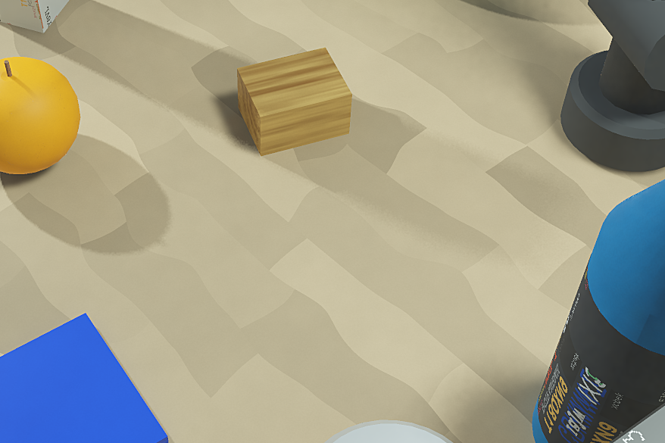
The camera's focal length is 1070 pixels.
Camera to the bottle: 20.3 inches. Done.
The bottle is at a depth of 20.3 inches.
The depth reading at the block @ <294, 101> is 32.2 inches.
